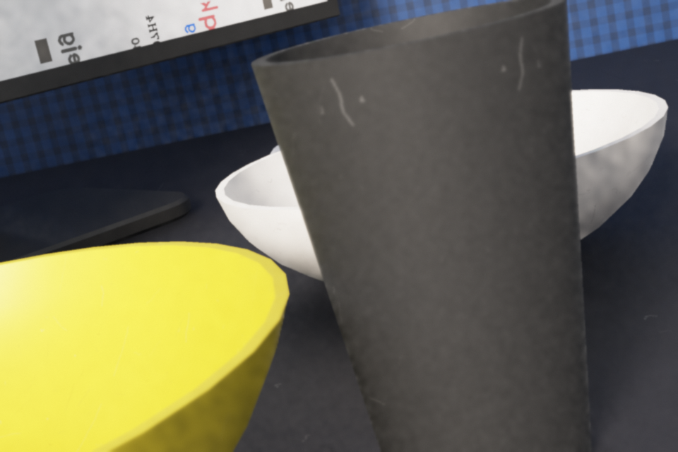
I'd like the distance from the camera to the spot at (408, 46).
19.7cm.

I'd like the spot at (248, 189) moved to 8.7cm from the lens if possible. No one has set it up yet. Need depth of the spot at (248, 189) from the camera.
42.9cm.

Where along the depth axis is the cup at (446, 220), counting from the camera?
20.8cm.

